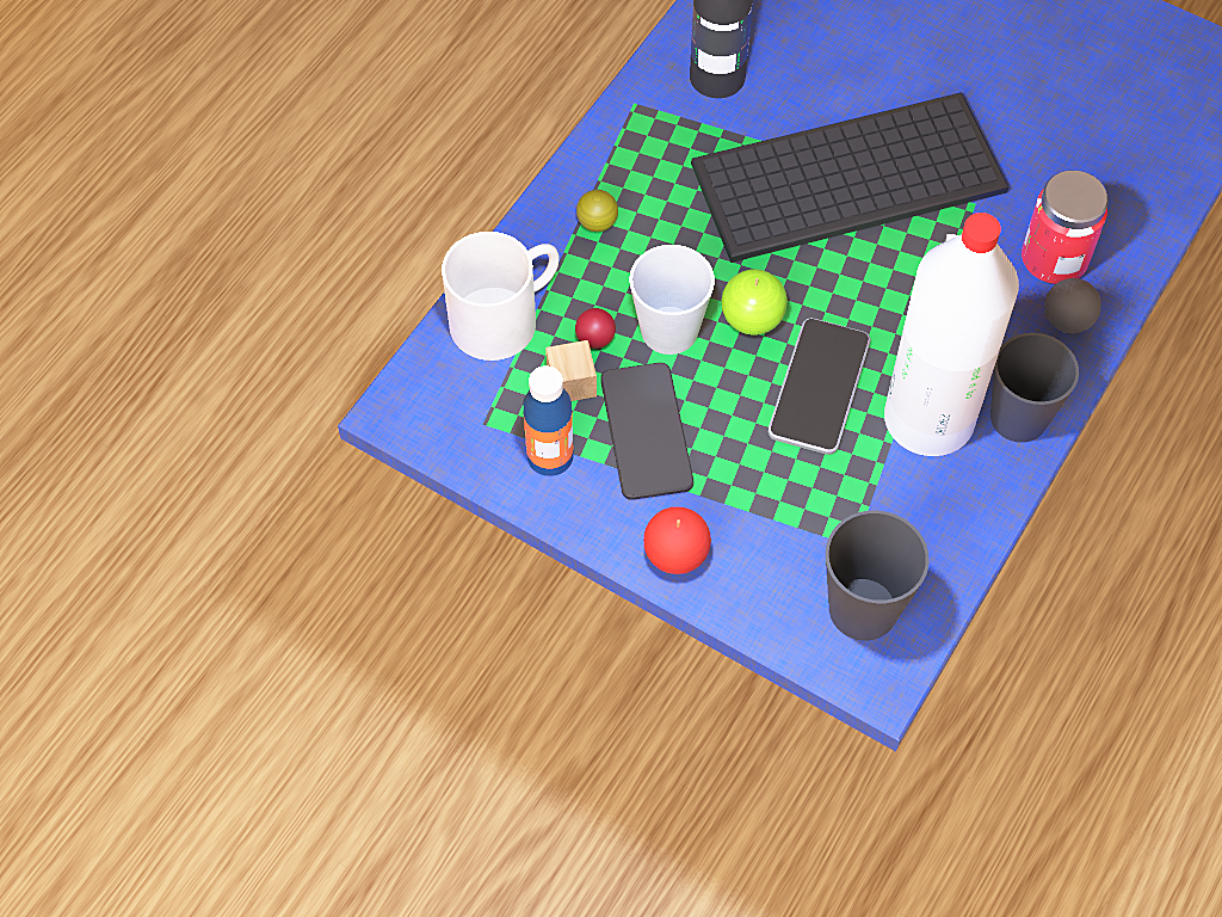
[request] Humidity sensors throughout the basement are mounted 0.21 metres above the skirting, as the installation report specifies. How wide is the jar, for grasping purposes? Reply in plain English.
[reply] Roughly 0.07 metres.
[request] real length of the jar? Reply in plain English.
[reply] Around 0.12 metres long.
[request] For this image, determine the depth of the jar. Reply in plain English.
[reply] I'd estimate 1.89 metres.
